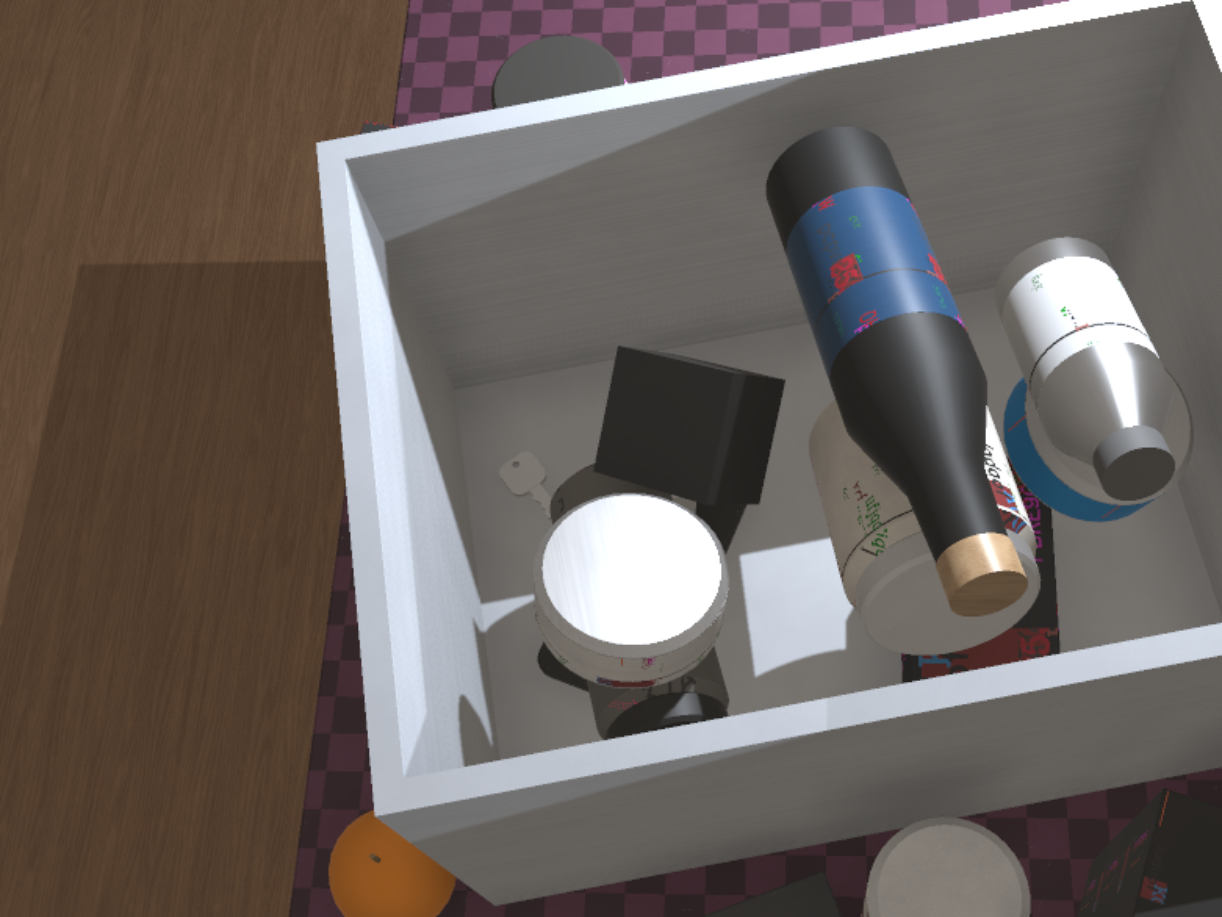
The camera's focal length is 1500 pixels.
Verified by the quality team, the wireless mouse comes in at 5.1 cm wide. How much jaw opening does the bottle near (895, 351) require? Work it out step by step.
Distance ~ 59.9 cm
Edges: (834, 397), (973, 348)
Apparent size = sqrt((973 - 834)**2 + (397 - 348)**2) = 147 px
Real size = distance * apparent size / focal length = 59.9 * 147 / 1500 = 5.9 cm
